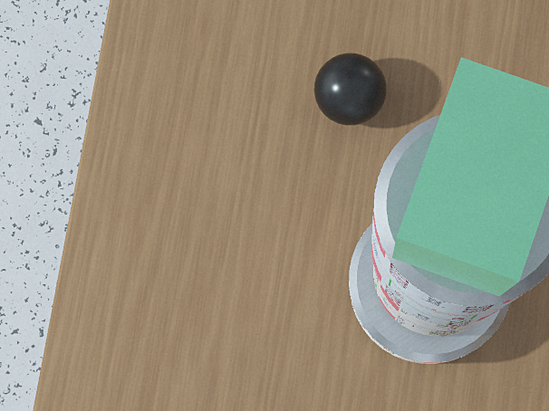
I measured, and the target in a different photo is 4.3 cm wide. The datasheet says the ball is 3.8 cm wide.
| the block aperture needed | 3.7 cm |
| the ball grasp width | 3.8 cm |
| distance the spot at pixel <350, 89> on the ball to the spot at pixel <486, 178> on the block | 31.3 cm |
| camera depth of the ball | 67.7 cm |
